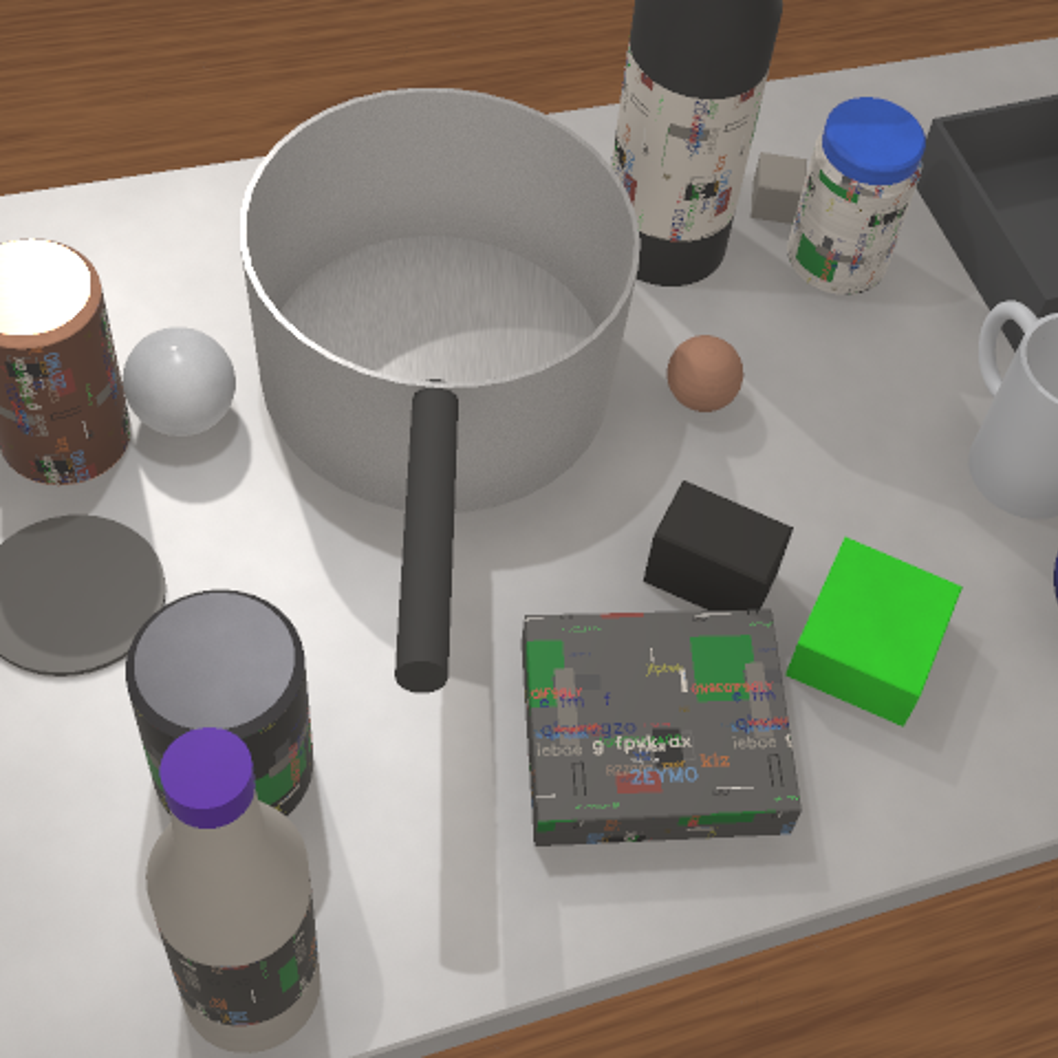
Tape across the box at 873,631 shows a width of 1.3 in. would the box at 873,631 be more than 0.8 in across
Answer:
Yes.
